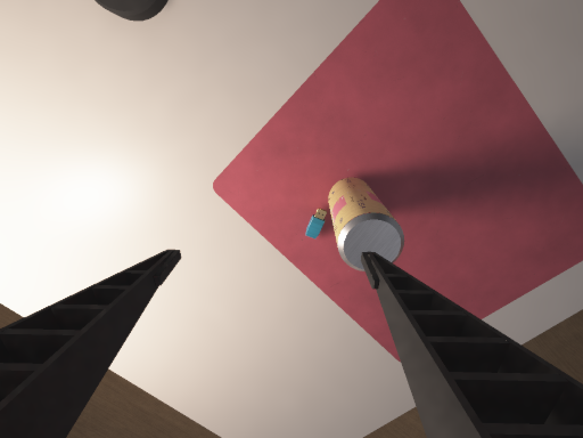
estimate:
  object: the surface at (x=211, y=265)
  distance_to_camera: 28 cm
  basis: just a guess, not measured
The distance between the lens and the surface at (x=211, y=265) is 39 cm.
